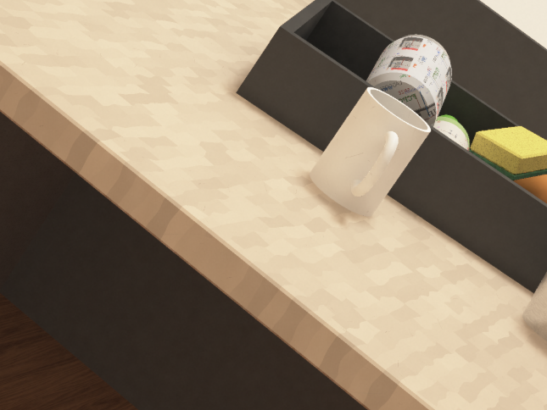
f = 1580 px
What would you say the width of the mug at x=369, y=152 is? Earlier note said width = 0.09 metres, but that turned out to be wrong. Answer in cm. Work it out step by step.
Distance from the camera ≈ 134.6 cm
Opposite edges: (338, 131), (400, 174)
Apparent size = √((400 - 338)² + (174 - 131)²) = 75 px
Real size = distance from the camera · apparent size / focal length = 134.6 · 75 / 1580 = 6.4 cm
